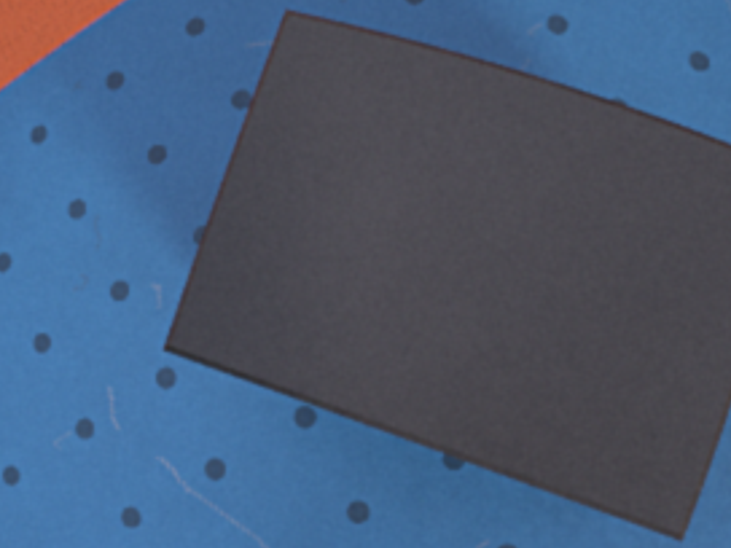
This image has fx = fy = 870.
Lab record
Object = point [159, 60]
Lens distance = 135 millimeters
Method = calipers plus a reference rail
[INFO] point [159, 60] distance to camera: 135 millimeters
